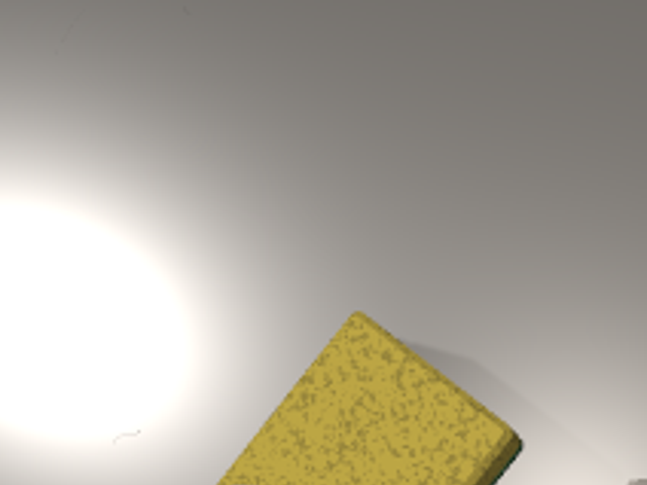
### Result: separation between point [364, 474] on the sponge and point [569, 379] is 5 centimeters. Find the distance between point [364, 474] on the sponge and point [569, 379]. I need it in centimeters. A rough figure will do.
5 centimeters

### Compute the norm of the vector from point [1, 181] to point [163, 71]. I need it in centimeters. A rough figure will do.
approx. 7 centimeters

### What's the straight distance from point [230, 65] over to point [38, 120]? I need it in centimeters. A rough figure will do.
approx. 8 centimeters

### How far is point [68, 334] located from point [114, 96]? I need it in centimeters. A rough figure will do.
approx. 8 centimeters

